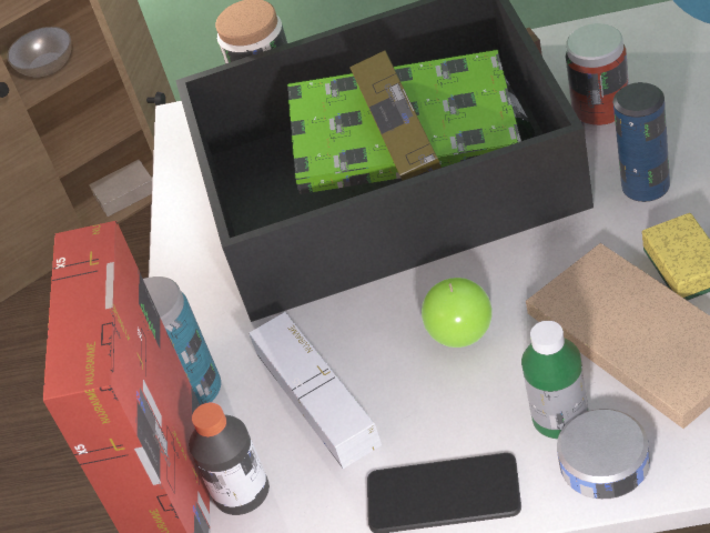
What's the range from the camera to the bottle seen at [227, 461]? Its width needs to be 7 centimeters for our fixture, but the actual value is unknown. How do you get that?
Physical span ≈ 5.5 cm
Edges: (200, 470), (253, 445)
Span in pixels = sqrt((253 - 200)^2 + (470 - 445)^2) = 59 px
Focal length ≈ 1480 px
Distance = focal length * physical span / span in pixels = 1480 * 5.5 / 59 = 138.0 cm
